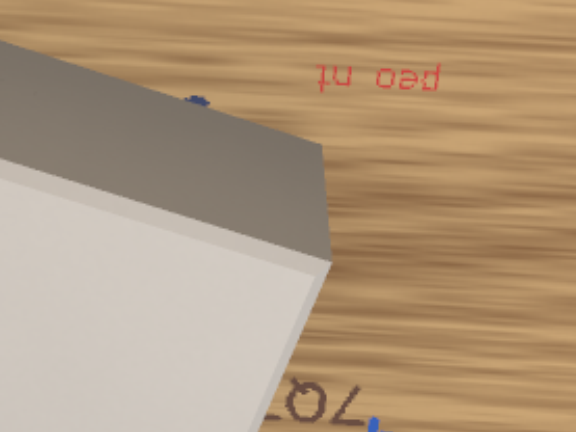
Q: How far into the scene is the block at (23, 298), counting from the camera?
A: about 96 millimeters
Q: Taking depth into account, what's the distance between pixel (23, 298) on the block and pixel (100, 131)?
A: about 17 millimeters
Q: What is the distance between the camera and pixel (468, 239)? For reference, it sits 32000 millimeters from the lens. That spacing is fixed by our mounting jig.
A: It looks closer to 126 millimeters, so I'd double-check that 32000 millimeters.
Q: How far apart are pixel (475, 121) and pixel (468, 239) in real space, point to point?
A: about 15 millimeters
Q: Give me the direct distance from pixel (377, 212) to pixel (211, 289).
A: about 33 millimeters
